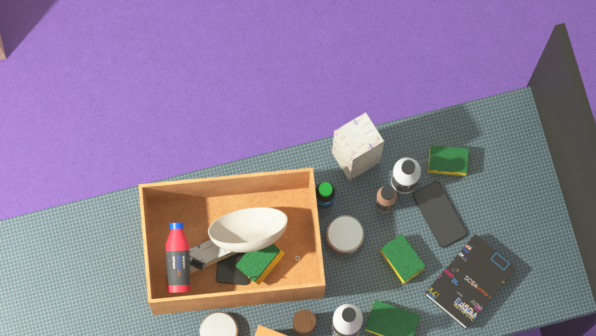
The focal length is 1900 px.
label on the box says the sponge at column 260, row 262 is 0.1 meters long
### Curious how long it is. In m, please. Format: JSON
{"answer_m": 0.1}

